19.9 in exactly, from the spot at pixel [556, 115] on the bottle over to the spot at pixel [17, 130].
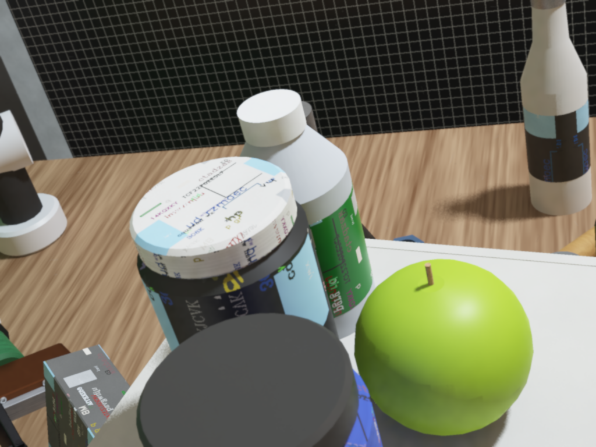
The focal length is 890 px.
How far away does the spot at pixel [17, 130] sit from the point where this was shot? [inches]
It's 34.2 in away.
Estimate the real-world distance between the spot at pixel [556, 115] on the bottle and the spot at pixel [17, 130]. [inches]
19.9 in, going by the figure you gave.
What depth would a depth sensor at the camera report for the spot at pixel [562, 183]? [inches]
29.5 in from the camera.
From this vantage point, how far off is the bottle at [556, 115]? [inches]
It's 28.1 in away.
